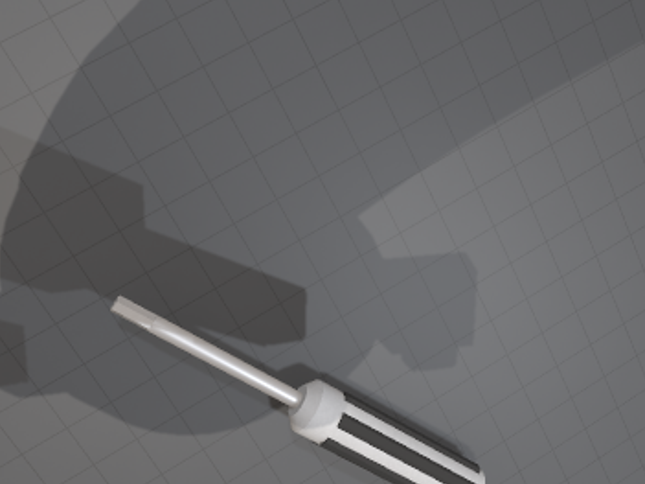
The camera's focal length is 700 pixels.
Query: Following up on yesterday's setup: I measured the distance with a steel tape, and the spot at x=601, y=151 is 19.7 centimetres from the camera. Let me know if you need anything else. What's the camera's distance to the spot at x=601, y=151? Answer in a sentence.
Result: No need to estimate: it's 19.7 centimetres.
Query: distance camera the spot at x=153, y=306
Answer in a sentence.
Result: It's 17.9 centimetres away.
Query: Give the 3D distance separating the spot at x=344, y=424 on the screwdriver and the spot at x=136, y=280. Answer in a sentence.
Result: I get 6.4 centimetres.
